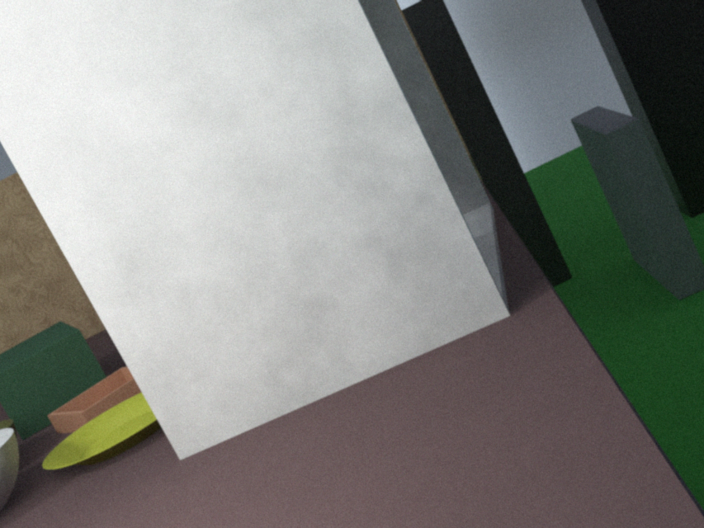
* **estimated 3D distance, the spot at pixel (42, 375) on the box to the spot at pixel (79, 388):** 4.9cm
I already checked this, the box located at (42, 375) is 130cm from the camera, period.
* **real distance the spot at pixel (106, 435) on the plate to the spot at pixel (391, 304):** 41.5cm
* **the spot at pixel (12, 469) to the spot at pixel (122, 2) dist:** 47cm
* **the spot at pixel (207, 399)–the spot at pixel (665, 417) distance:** 153.4cm
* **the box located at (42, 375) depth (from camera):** 130cm
